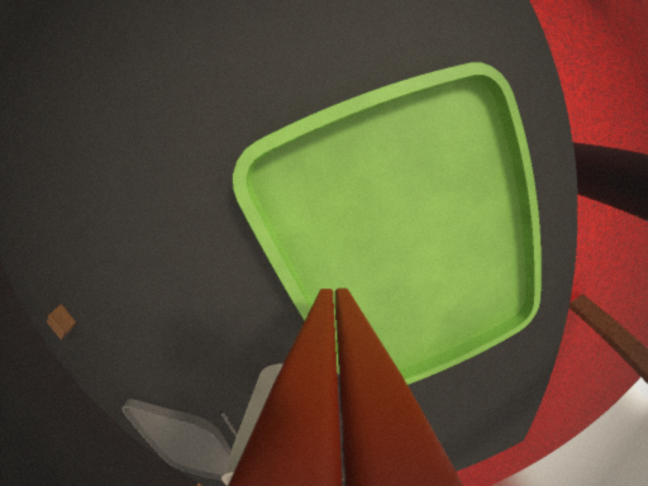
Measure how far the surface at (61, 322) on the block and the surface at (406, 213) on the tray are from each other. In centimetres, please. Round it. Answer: 36
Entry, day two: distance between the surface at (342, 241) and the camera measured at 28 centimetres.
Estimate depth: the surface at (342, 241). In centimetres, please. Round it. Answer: 28
